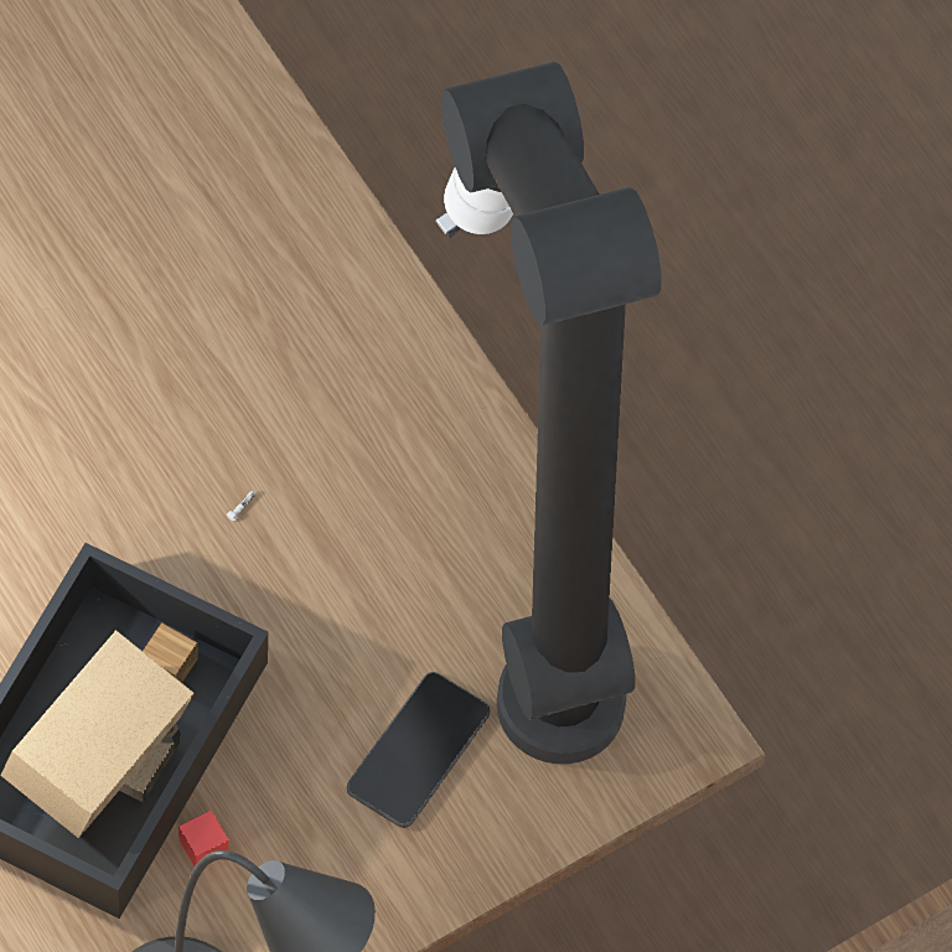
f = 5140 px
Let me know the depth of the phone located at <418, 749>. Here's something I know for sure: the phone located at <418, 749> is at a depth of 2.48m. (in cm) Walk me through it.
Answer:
Depth: about 248.0 cm (given)
There's nothing to calculate: the depth is 248.0 cm.
